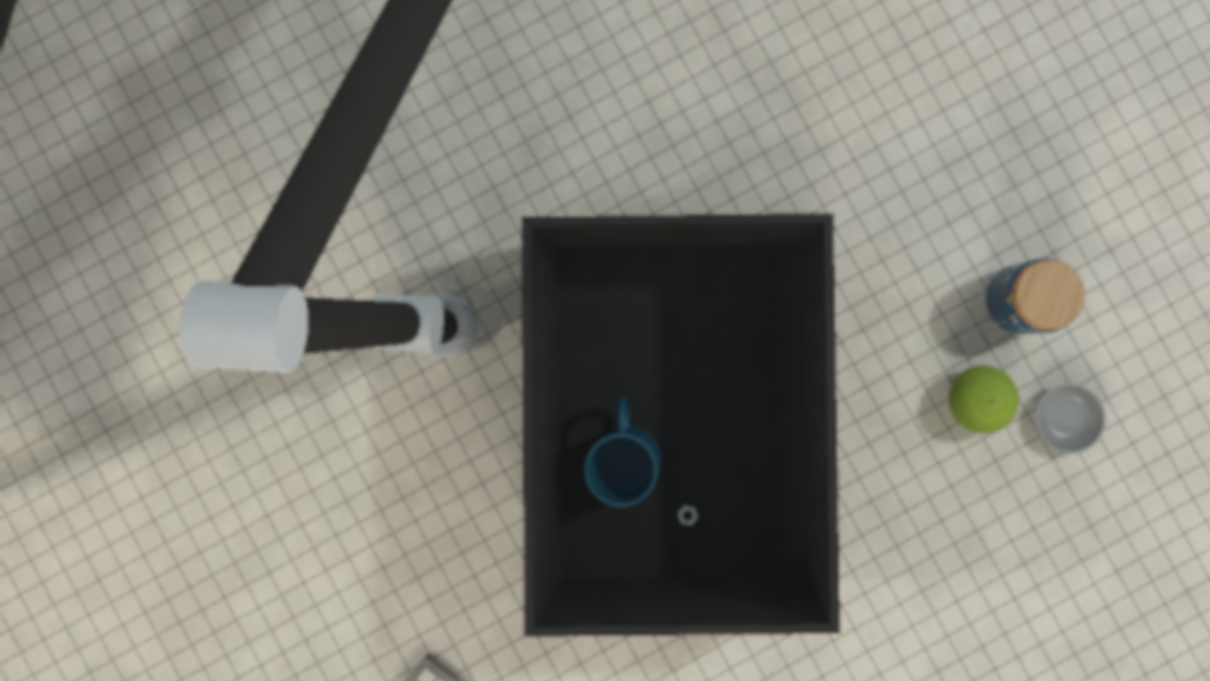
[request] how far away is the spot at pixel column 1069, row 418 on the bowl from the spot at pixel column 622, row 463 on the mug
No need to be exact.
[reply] ~52 centimeters
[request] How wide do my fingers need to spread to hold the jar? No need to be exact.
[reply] I'd put it at 8 centimeters.
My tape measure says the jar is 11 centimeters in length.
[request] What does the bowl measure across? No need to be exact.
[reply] 8 centimeters
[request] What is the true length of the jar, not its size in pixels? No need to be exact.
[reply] Using the given value, 11 centimeters.
